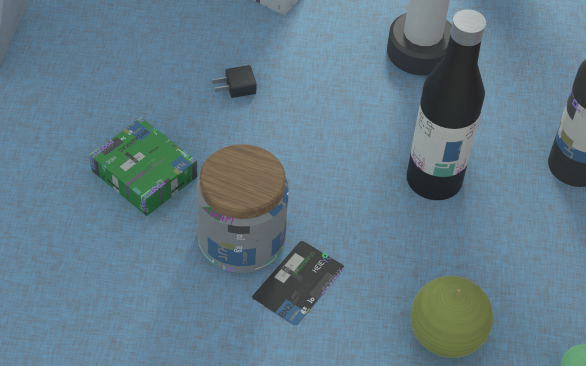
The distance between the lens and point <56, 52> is 135.6 cm.
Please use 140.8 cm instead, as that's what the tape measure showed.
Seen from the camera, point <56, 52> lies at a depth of 140.8 cm.
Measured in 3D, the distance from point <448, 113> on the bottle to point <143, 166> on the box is 32.8 cm.
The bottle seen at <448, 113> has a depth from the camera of 118.7 cm.
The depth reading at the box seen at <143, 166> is 127.2 cm.
